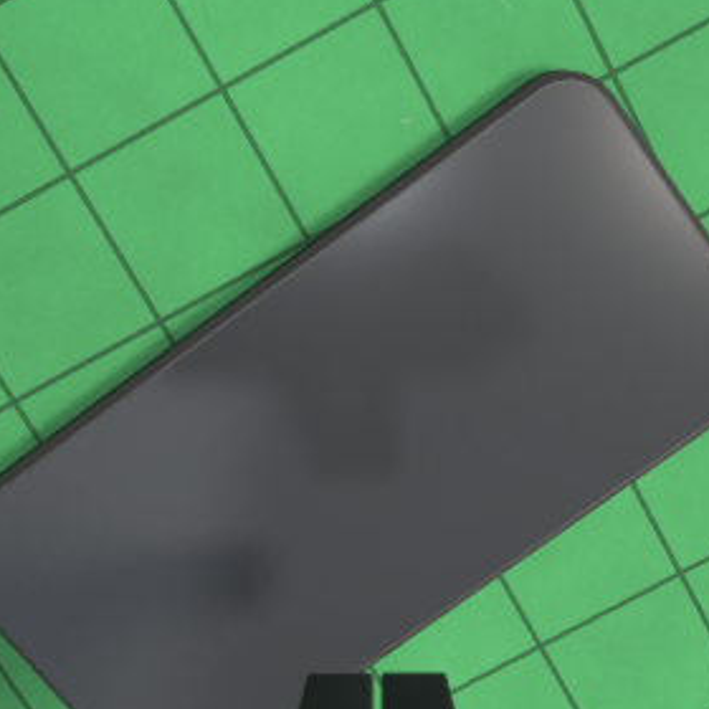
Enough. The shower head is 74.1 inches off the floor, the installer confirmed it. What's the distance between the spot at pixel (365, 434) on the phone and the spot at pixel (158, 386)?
1.5 inches

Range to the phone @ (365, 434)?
8.3 inches

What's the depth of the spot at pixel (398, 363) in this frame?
8.1 inches

